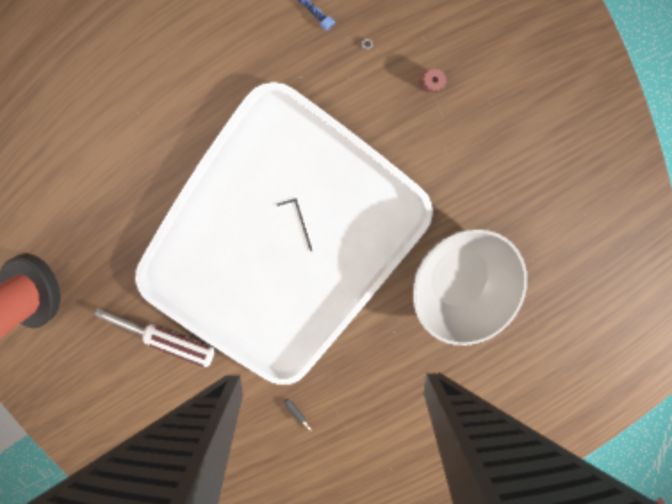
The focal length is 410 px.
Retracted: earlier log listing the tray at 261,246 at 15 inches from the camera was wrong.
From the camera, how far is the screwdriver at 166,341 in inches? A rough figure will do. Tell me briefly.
About 16 inches.
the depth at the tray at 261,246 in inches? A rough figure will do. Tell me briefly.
Depth: 16 inches.
